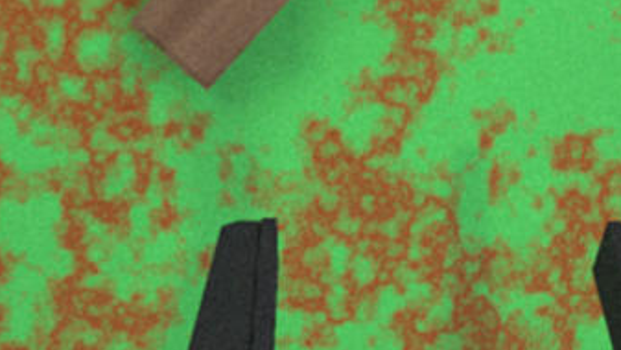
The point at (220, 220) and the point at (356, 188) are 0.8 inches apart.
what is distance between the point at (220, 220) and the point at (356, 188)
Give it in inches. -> I'll go with the given 0.8 inches.
